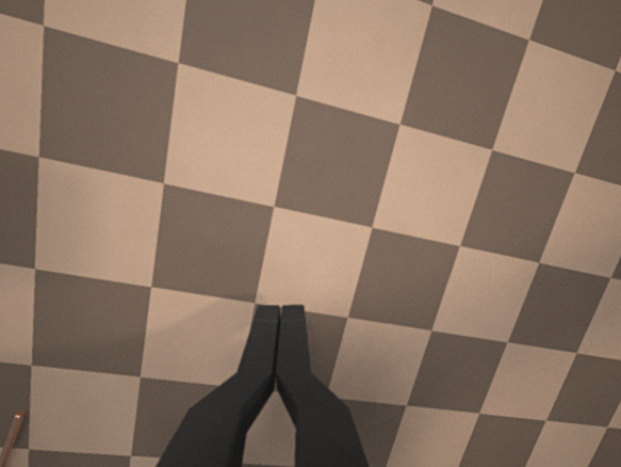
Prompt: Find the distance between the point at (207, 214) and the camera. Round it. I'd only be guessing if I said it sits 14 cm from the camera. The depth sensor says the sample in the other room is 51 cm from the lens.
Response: 11 cm

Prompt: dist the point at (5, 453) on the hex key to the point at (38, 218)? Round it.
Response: 11 cm

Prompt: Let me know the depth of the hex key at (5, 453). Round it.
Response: 11 cm

